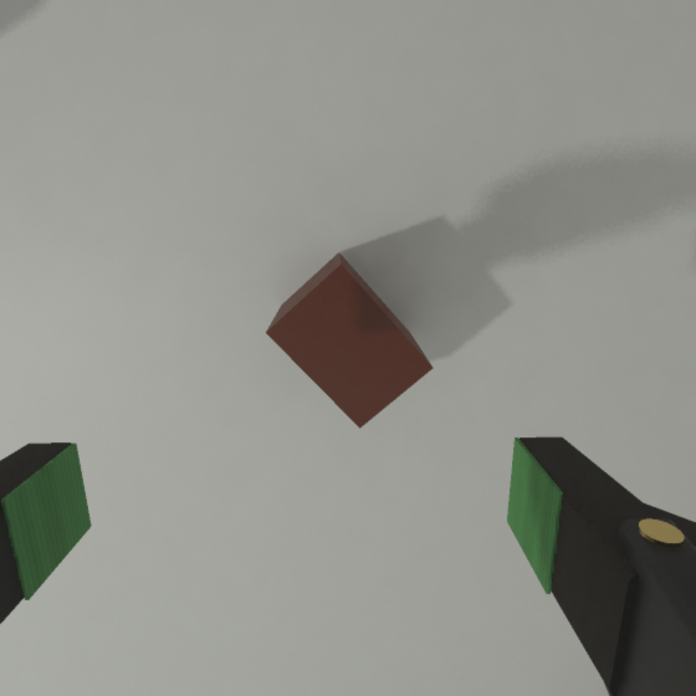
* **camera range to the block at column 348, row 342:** 15.8cm
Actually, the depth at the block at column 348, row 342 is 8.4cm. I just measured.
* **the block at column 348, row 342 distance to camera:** 8.4cm
